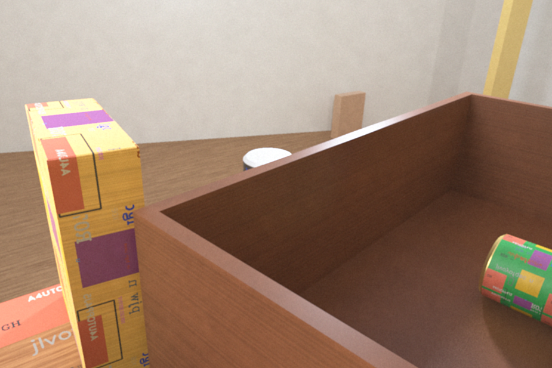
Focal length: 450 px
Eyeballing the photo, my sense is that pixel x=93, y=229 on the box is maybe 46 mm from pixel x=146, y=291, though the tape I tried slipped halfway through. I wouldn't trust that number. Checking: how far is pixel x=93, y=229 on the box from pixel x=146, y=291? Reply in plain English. ~62 mm
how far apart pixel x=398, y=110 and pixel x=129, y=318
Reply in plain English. ~4301 mm
